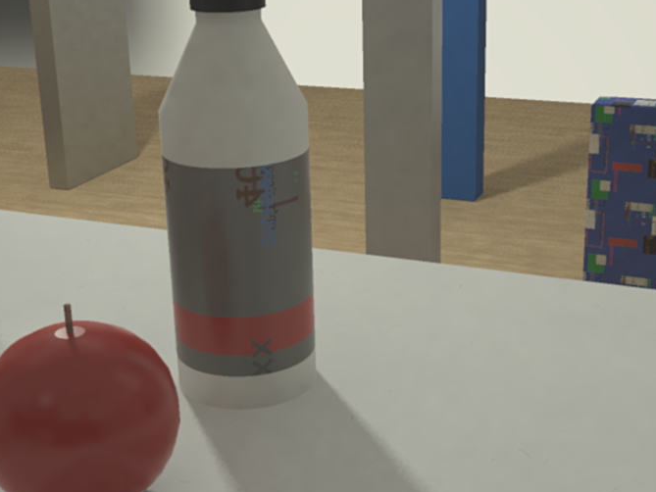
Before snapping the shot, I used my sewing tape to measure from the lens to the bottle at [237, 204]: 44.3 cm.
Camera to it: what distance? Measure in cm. 44.3
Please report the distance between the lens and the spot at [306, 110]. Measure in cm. 45.6
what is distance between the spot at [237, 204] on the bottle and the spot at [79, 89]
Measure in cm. 358.5
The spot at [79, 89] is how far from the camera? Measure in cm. 389.5
